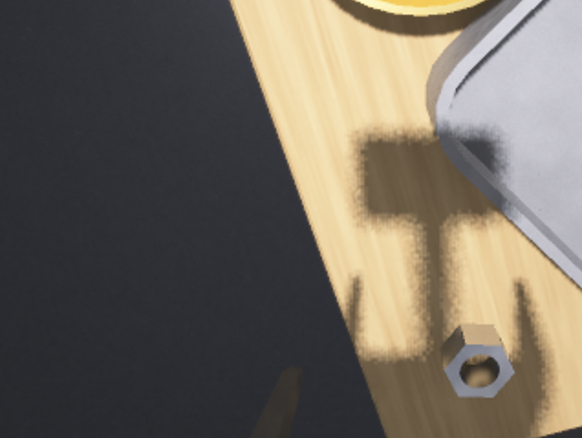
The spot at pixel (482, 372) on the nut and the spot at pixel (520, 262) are 2.5 inches apart.
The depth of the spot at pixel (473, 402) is 11.9 inches.
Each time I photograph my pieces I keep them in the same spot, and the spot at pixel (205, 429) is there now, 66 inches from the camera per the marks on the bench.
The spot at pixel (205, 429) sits 66 inches from the camera.
